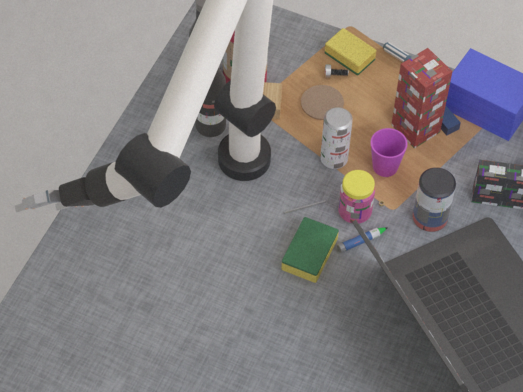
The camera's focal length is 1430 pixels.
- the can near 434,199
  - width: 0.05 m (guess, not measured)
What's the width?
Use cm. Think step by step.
Distance ≈ 259.2 cm
Edge pixels: (416, 196), (451, 203)
Size in pixels = √((451 - 416)² + (203 - 196)²) = 36 px
Physical size = distance × size in pixels / focal length = 259.2 × 36 / 1430 = 6.5 cm
